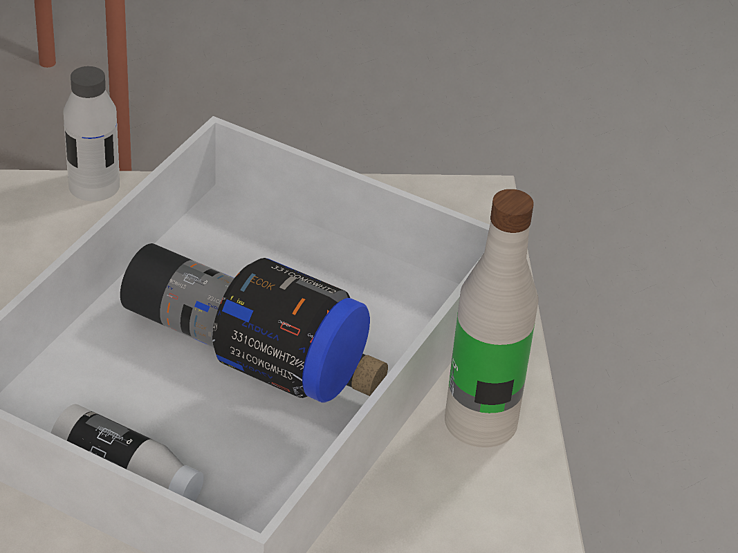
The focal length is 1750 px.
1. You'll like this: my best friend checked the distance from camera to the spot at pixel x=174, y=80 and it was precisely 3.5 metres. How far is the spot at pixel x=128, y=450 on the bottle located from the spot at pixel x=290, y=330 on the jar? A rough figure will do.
0.2 metres.
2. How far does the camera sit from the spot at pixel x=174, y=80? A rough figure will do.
3.5 metres.
